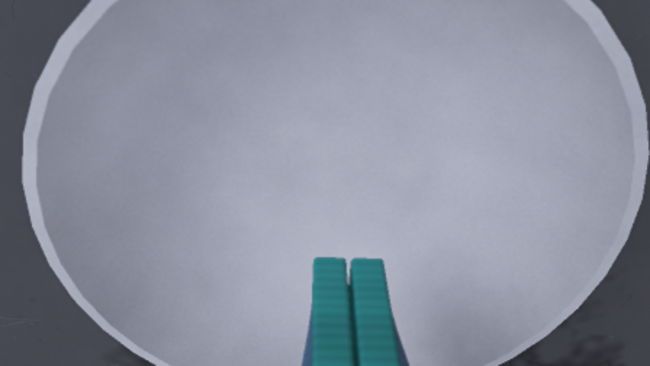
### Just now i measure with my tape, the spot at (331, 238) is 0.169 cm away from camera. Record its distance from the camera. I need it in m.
I think there's been a mix-up: it looks like 0.169 meters, not 0.169 cm.

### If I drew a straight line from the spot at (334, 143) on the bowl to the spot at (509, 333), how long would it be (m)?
0.079 meters

